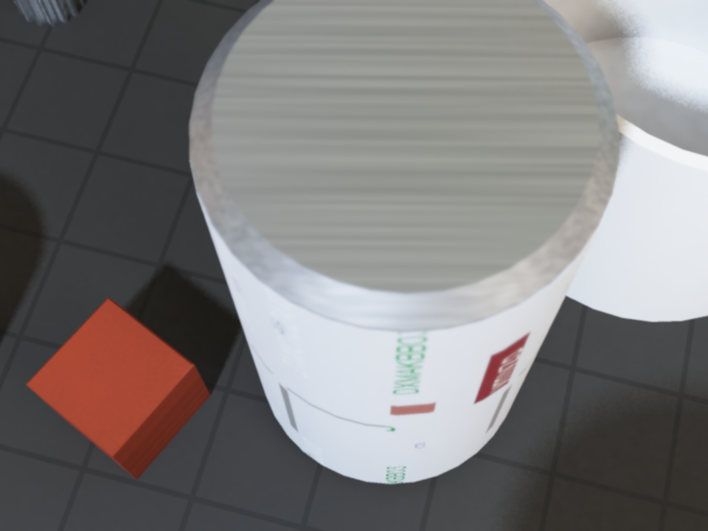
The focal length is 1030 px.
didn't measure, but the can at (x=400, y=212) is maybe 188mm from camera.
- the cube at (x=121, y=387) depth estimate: 236mm
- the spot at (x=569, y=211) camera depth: 147mm
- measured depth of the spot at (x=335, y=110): 154mm
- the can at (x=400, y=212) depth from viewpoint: 148mm
